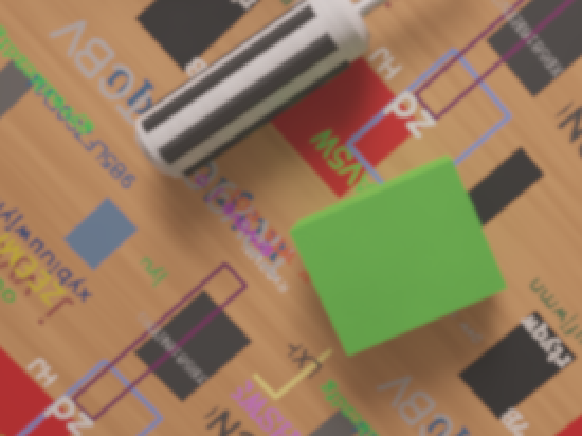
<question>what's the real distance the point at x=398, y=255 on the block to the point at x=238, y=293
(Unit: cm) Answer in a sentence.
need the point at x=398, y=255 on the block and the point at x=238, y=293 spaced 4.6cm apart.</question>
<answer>The Euclidean distance from the point at x=398, y=255 on the block to the point at x=238, y=293 measures 6.1 centimetres.</answer>
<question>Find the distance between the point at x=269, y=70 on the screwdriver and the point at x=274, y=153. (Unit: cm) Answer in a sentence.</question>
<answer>As the crow flies, the point at x=269, y=70 on the screwdriver to the point at x=274, y=153 is 3.4 centimetres.</answer>
